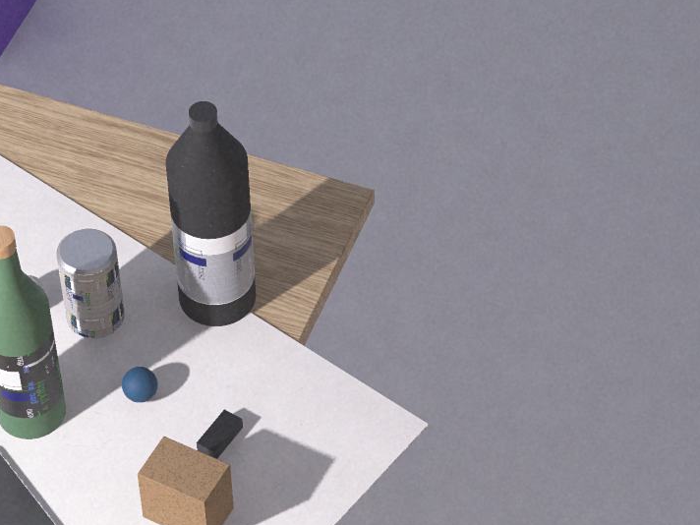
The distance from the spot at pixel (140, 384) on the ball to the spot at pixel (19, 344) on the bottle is 0.18 meters.
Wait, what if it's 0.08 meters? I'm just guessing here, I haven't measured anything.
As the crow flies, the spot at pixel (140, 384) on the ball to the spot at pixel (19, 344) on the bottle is 0.18 meters.
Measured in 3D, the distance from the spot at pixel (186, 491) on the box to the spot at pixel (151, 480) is 0.04 meters.
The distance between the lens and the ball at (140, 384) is 2.71 meters.
